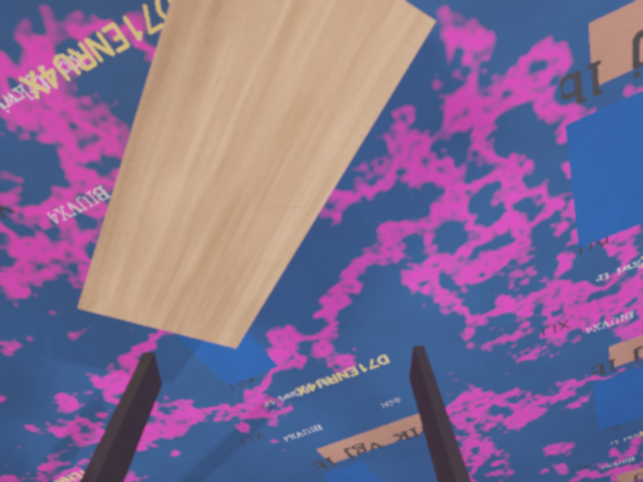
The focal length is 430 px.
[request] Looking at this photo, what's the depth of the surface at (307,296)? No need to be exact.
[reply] 17 cm
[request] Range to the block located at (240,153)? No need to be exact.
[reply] 10 cm
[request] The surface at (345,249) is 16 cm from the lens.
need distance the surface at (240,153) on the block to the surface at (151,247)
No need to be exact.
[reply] 4 cm
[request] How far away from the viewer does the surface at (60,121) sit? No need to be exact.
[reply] 12 cm
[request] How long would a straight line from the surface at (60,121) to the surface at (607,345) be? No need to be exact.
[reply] 25 cm
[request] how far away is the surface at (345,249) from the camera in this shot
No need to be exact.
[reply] 16 cm
